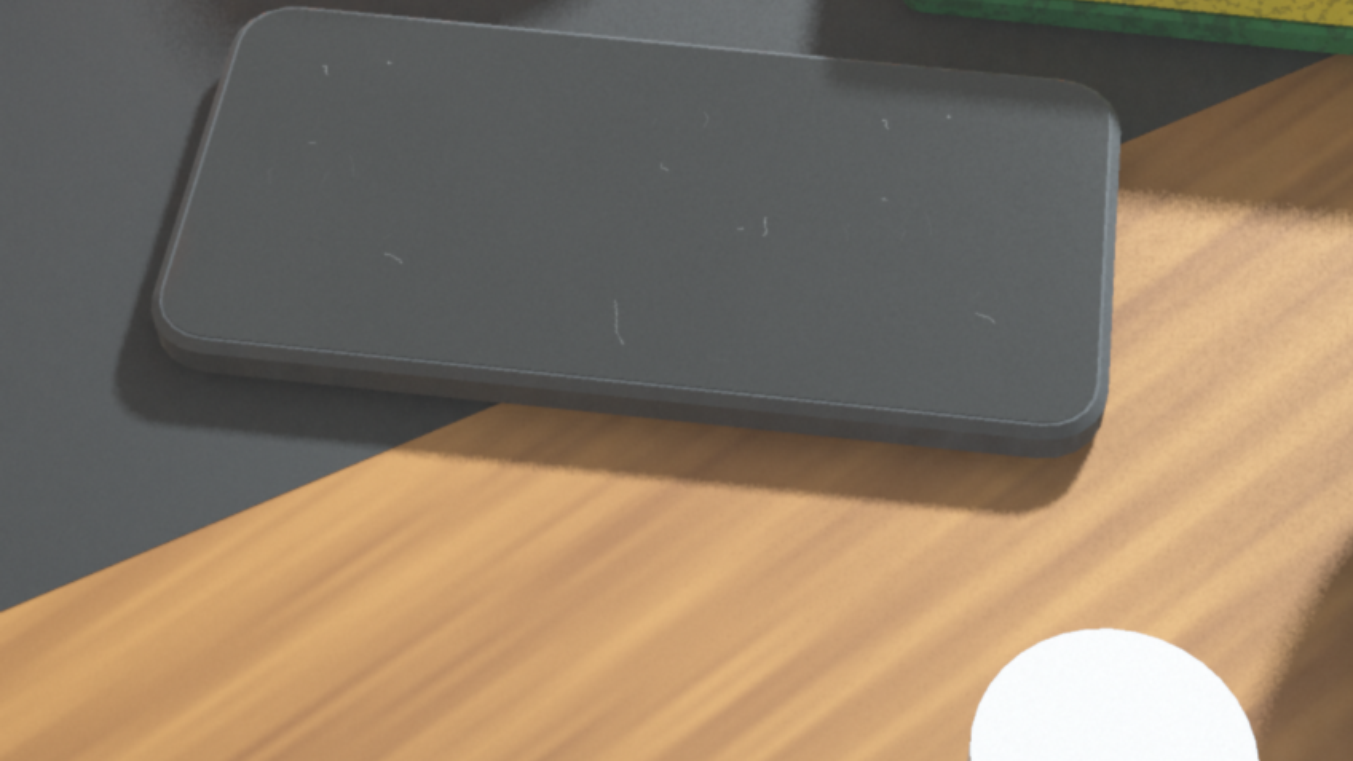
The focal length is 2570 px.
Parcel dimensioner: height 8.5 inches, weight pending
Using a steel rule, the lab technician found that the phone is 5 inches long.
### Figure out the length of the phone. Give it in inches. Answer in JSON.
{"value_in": 5}

